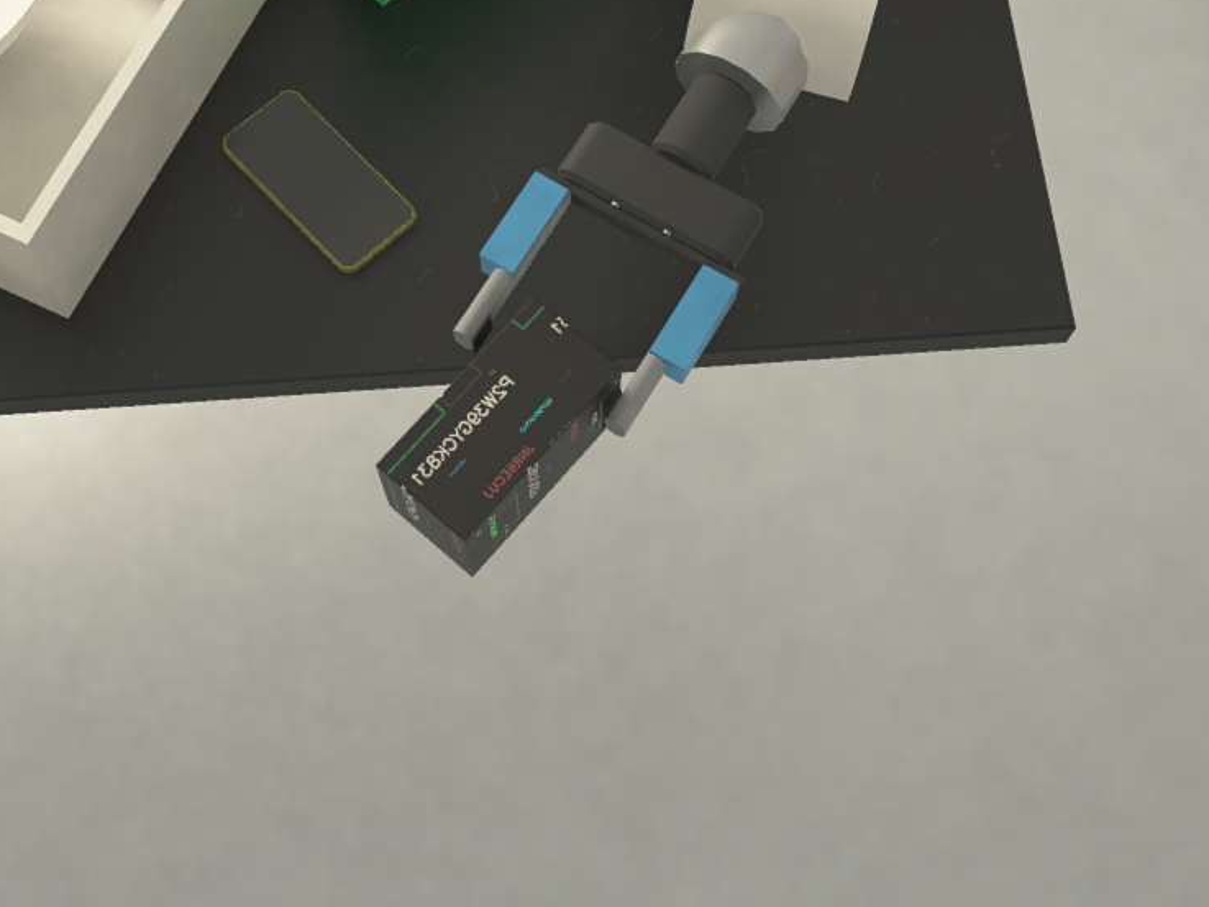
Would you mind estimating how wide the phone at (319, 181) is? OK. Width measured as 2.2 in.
2.2 in.
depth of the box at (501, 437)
32.4 in.
